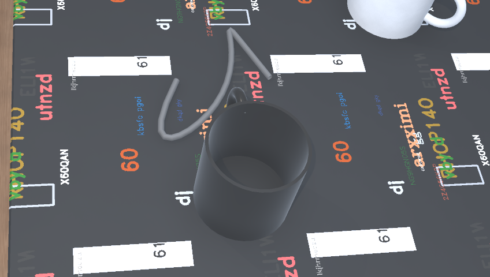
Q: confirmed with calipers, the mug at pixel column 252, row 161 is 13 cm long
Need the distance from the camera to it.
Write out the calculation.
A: Physical span: about 13.0 cm (given)
Opposite edges: (218, 233), (277, 105)
Apparent span = sqrt((277 - 218)^2 + (233 - 105)^2) = 141 px
Focal length: about 760 px
Distance = focal length * physical span / apparent span = 760 * 13.0 / 141 = 70.1 cm
